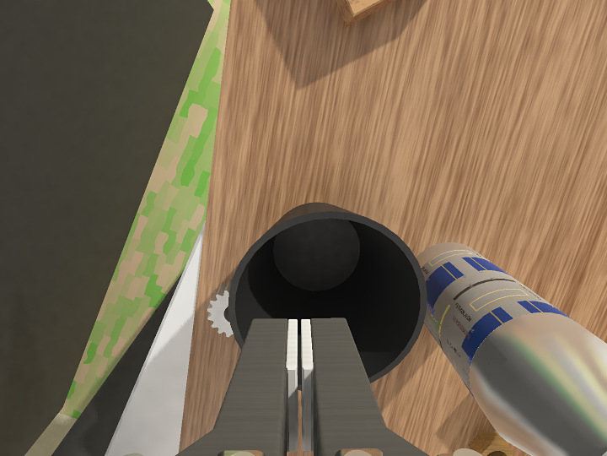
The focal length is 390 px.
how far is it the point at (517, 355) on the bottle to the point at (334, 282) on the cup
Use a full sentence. In the real scene, the point at (517, 355) on the bottle and the point at (334, 282) on the cup are separated by 124 mm, point to point.
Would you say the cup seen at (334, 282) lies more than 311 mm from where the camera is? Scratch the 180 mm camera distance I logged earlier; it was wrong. Nope.
